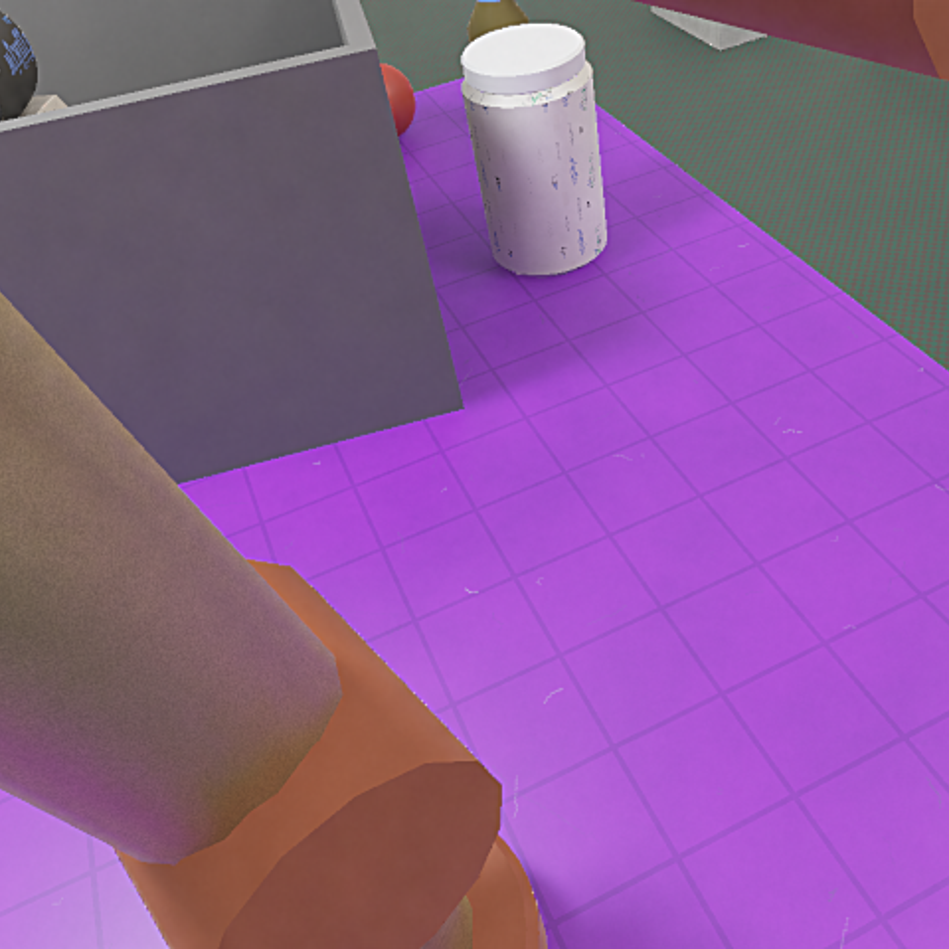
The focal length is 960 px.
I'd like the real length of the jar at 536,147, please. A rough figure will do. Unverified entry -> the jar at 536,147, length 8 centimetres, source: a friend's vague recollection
Approx. 16 centimetres
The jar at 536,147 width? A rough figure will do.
Approx. 8 centimetres
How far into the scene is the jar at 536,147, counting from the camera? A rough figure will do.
Approx. 61 centimetres
